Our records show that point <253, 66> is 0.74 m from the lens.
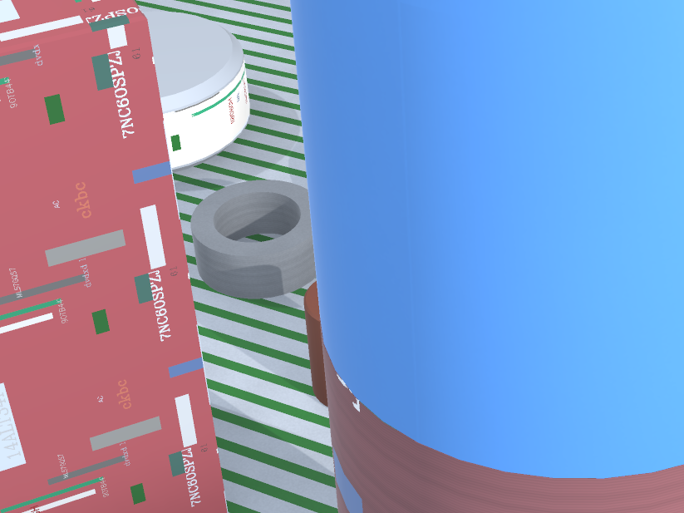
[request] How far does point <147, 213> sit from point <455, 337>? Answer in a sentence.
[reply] A string stretched from point <455, 337> to point <147, 213> would measure 0.187 m.
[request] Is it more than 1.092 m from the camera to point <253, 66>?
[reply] no
